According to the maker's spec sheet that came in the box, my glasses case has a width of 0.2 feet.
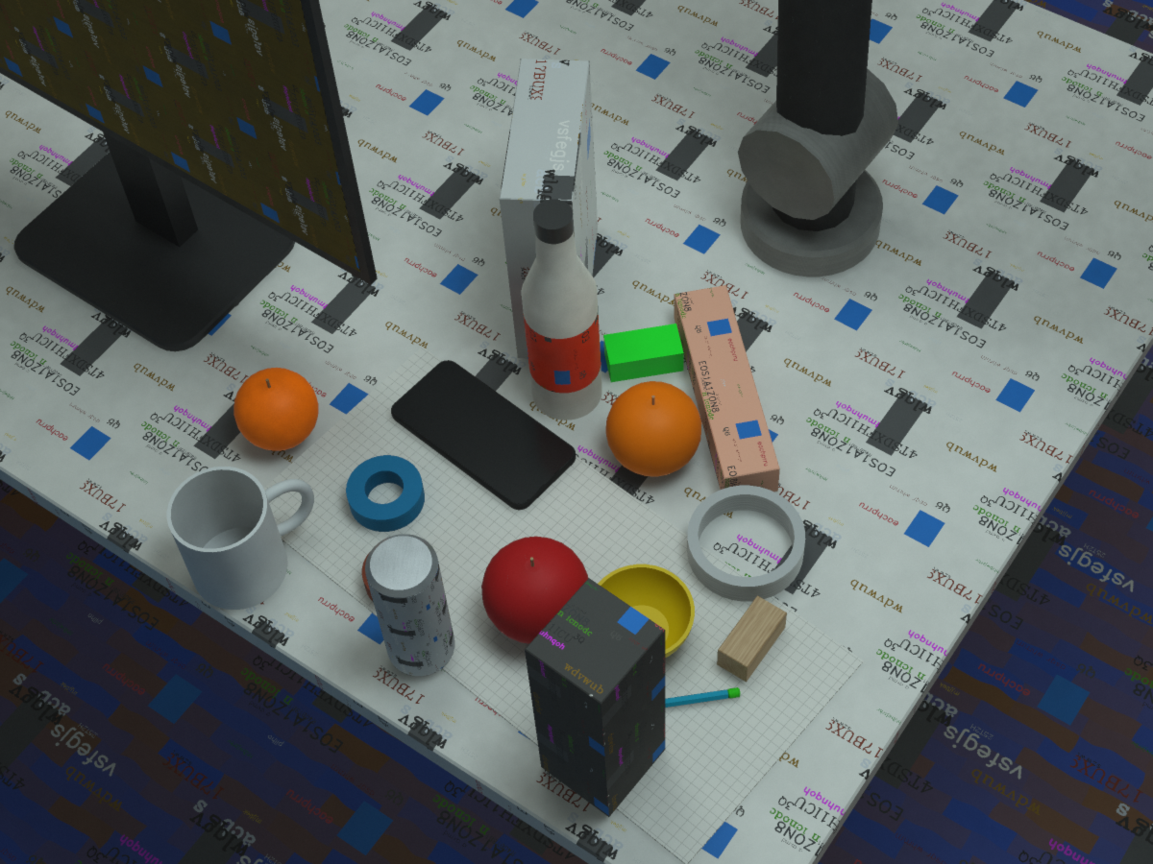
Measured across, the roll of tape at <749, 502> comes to 0.3 feet.
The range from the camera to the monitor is 4.7 feet.
